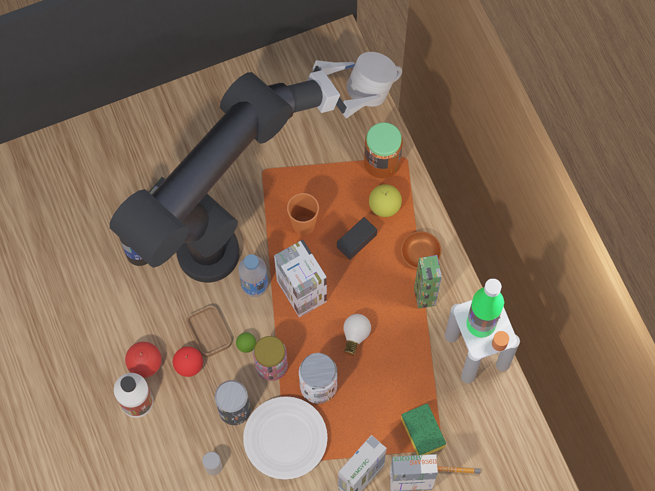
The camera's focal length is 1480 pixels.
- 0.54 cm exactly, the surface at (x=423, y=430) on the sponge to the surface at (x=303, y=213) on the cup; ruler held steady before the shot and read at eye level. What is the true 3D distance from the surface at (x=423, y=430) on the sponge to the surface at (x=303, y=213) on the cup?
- About 0.54 m, going by the photo. Is 0.54 cm a typo?
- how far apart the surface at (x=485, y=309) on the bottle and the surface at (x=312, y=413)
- Roughly 0.47 m in a straight line.
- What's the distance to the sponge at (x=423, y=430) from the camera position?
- That's 3.02 m.
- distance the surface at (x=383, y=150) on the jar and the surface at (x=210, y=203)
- Straight line: 0.4 m.
